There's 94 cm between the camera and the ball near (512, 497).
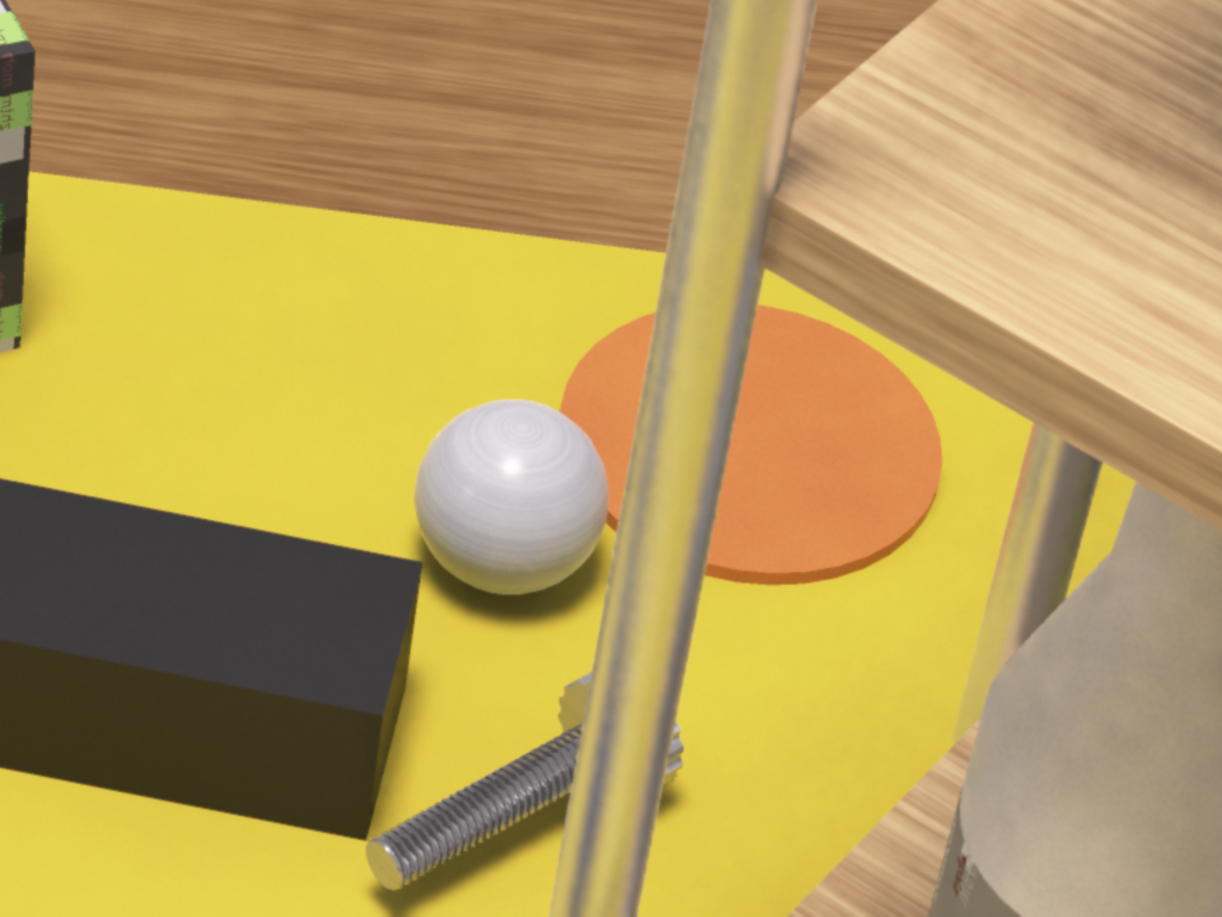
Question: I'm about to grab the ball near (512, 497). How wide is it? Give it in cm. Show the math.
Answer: Distance from the camera = 94.0 cm (given)
Endpoints: (416, 515), (606, 477)
Size in pixels = √((606 − 416)² + (515 − 477)²) = 194 px
Focal length ≈ 4710 px
Actual size = distance from the camera × size in pixels / focal length = 94.0 × 194 / 4710 = 3.9 cm
